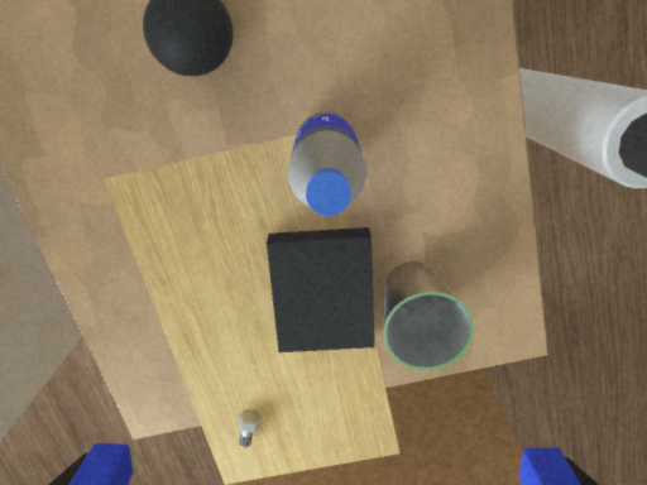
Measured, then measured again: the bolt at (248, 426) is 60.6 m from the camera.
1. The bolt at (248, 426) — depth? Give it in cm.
That 60.6 m doesn't fit this picture. I'd estimate 60.6 centimetres.
